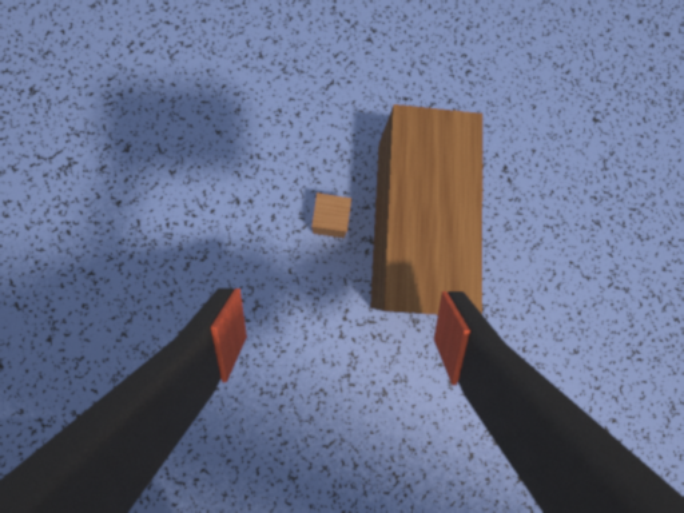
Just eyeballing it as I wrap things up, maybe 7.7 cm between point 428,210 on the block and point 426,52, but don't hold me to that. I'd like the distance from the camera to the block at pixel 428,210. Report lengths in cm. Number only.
14.4
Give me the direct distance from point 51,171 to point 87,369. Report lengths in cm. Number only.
11.4
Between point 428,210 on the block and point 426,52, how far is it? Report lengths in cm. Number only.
12.7
